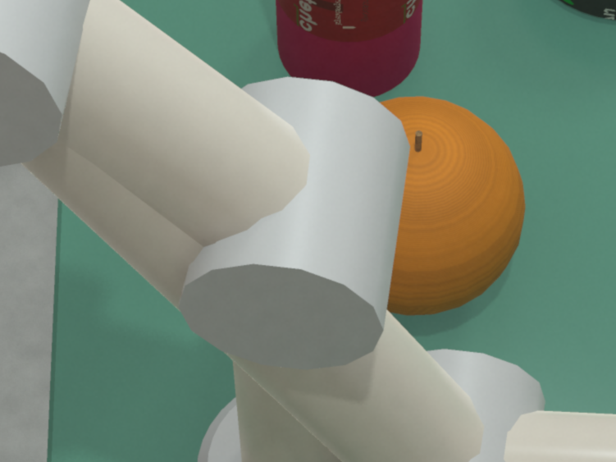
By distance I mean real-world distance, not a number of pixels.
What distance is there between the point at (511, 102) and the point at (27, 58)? approx. 0.392 m
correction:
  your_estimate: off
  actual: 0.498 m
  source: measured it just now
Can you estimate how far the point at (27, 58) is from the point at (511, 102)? 0.498 m
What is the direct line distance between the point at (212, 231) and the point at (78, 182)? approx. 0.052 m
